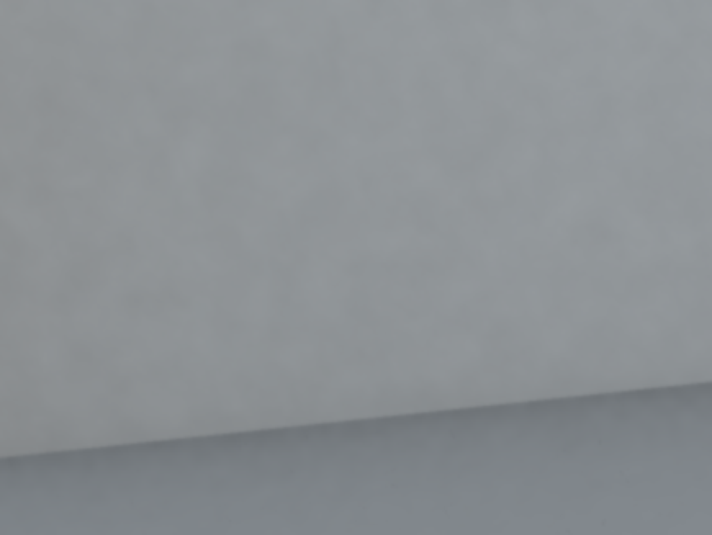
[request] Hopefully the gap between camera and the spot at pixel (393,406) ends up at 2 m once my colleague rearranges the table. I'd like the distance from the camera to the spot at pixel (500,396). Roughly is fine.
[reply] 3.4 m
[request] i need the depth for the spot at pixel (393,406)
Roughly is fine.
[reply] 3.5 m
